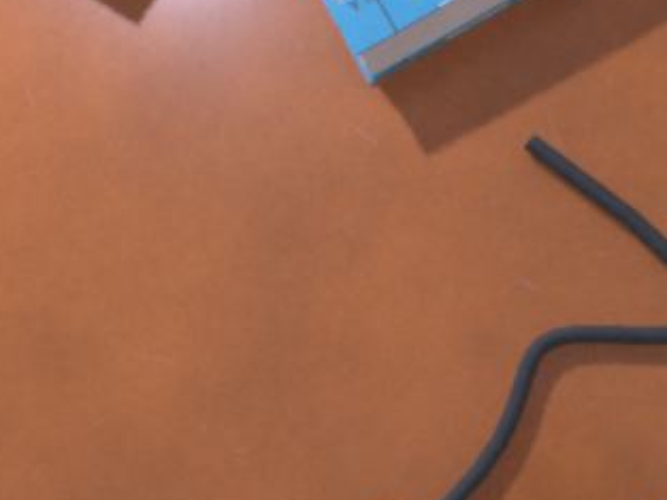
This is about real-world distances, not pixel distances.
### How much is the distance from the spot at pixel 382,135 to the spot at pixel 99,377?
roughly 0.133 m

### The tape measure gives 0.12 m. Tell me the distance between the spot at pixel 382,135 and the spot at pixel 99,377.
It's 0.12 m.

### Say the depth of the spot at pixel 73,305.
Depth: 0.273 m.

